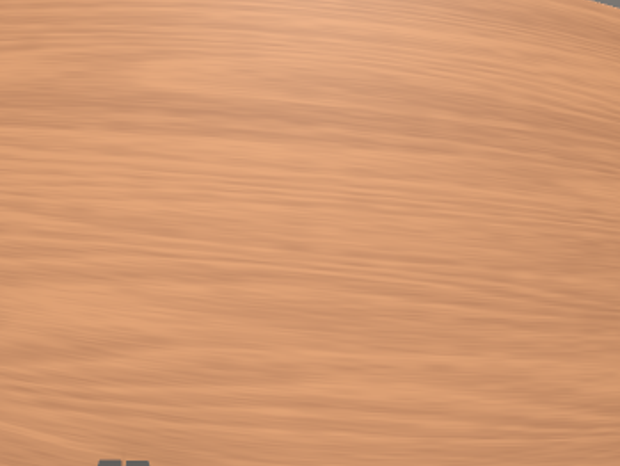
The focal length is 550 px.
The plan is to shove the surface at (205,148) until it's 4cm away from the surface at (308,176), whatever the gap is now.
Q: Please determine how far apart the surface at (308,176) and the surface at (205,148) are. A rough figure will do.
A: 3cm
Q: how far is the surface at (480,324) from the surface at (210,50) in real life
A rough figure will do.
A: 12cm
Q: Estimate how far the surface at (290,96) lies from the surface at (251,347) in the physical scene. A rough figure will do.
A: 8cm
